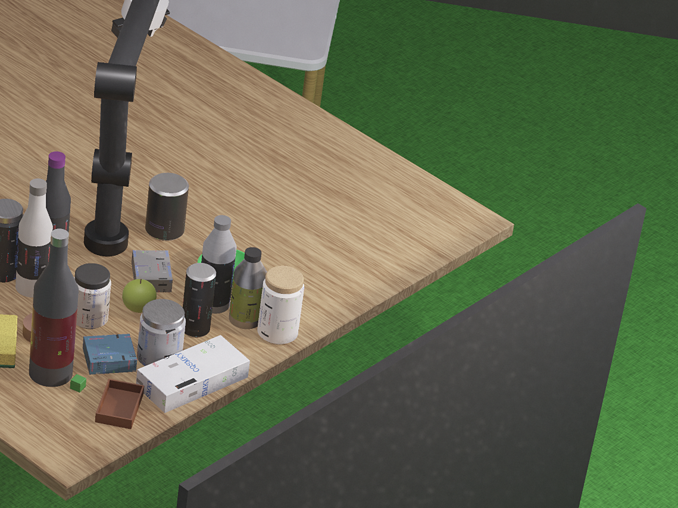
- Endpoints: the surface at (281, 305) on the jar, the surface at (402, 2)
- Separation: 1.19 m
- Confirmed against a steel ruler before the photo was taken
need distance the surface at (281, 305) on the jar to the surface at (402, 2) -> 1.19 m.
